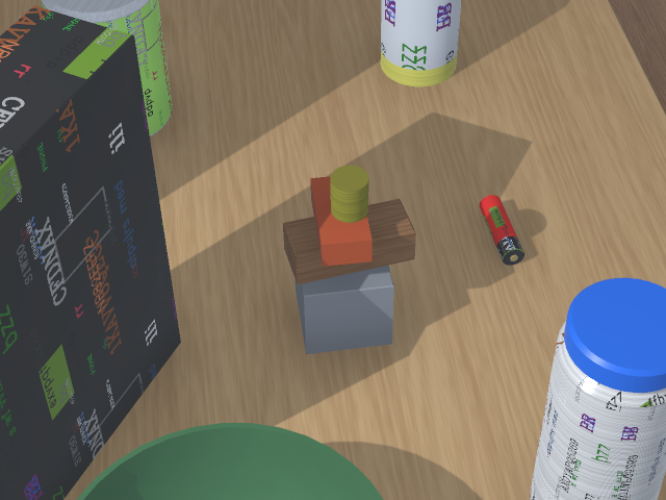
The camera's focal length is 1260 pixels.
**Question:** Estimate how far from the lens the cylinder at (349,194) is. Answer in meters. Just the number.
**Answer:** 0.666

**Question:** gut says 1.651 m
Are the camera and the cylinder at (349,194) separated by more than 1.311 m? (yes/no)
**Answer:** No

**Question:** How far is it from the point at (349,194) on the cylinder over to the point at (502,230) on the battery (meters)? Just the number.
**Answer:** 0.153

